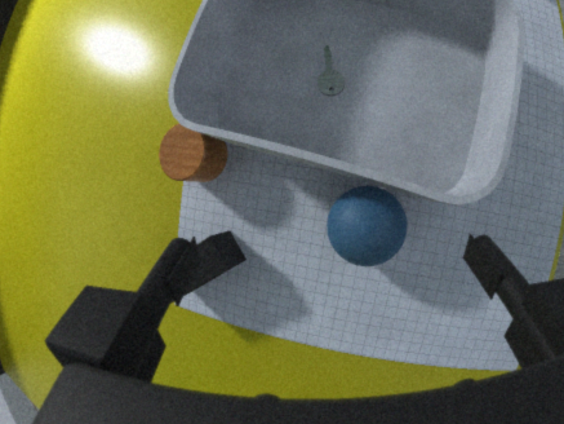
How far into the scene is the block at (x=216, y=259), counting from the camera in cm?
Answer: 22.4cm
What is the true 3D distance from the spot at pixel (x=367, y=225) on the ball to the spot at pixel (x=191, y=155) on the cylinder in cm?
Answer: 14.2cm
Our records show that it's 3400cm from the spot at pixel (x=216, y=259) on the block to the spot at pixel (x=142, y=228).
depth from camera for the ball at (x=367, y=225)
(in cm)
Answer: 17.3cm
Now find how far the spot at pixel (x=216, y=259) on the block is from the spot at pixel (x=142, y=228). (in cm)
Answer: Roughly 12.1cm. The 3400cm figure must have the wrong number or unit.
